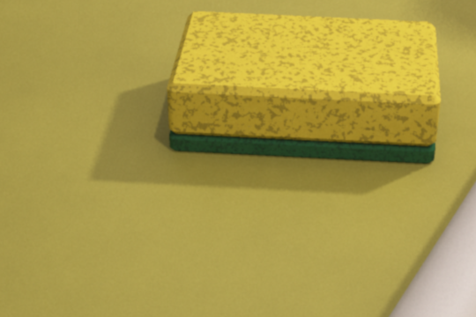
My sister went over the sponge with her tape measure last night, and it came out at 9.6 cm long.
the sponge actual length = 9.6 cm
